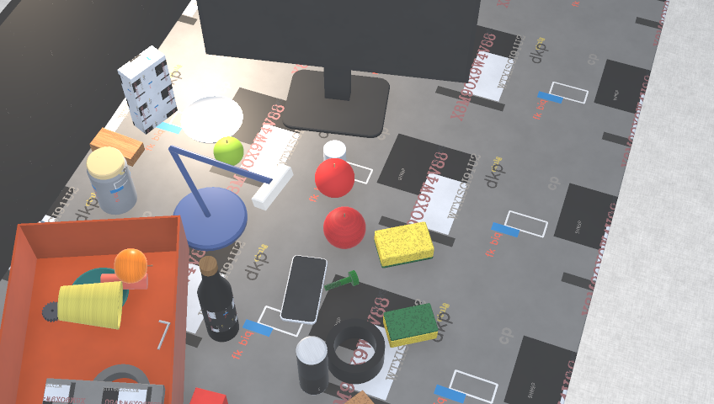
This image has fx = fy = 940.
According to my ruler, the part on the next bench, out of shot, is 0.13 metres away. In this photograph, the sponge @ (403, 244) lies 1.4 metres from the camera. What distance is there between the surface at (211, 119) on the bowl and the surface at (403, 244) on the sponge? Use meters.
about 0.41 metres

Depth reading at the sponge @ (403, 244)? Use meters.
1.4 metres

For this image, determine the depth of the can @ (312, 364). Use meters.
about 1.21 metres

